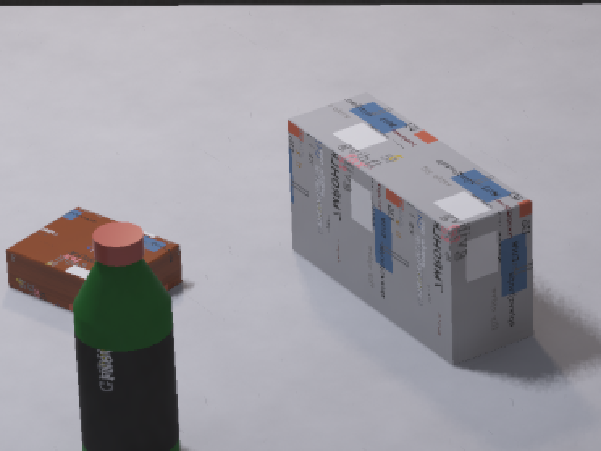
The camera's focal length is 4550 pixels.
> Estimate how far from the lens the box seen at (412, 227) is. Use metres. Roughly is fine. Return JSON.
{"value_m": 2.8}
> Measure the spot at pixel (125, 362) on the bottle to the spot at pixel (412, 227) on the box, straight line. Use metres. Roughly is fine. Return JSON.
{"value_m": 0.2}
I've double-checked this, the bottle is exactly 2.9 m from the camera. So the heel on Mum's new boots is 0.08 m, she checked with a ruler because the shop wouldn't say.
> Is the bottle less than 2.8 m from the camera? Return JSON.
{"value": false}
